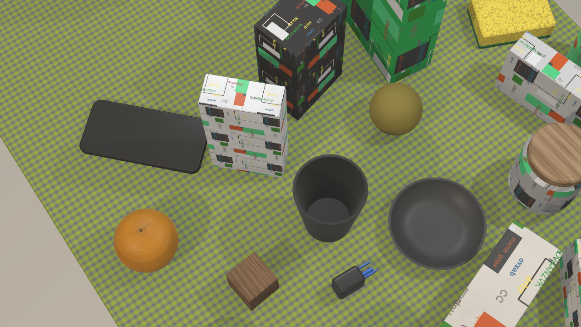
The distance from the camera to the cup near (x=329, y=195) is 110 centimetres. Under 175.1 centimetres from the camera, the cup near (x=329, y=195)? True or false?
True
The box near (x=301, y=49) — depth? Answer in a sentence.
It's 100.3 centimetres away.
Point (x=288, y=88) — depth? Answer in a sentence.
It's 109.1 centimetres away.
